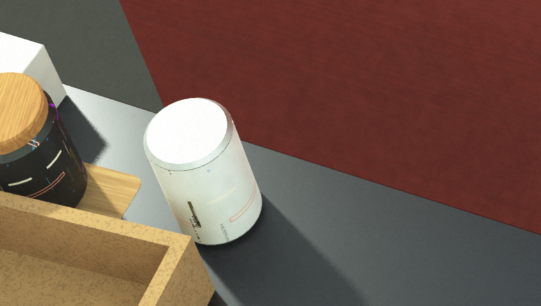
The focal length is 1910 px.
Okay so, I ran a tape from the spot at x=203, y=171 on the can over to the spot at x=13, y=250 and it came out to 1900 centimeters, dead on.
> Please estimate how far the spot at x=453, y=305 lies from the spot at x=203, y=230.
22 centimeters
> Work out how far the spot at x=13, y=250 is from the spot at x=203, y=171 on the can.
It looks closer to 21 centimeters, so I'd double-check that 1900 centimeters.
